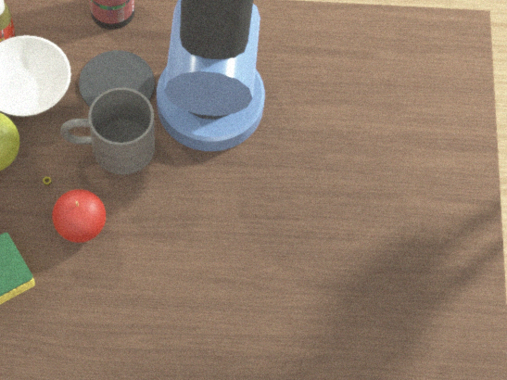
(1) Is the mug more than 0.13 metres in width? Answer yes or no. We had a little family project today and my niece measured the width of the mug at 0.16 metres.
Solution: Yes
